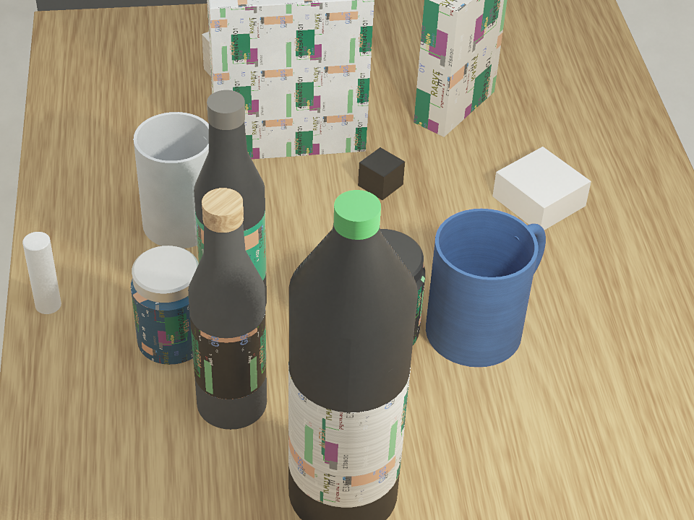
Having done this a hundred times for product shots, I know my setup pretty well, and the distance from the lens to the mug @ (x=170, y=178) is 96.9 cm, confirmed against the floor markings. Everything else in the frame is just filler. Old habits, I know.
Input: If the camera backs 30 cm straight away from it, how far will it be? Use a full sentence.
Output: Going by the figure you gave, it's 126.9 cm.
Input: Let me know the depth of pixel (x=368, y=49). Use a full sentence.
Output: In camera coordinates, pixel (x=368, y=49) has a depth of 103.6 cm.
